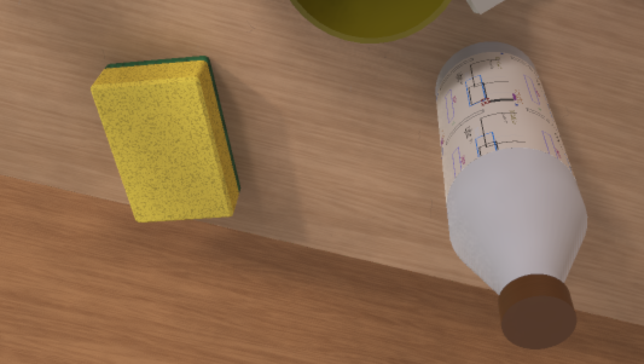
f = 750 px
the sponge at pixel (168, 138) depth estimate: 46.8 cm
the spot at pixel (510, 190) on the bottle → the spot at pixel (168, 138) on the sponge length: 22.9 cm
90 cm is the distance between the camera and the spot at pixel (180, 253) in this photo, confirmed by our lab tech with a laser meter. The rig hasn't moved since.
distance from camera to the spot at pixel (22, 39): 47.3 cm
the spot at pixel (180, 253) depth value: 90 cm
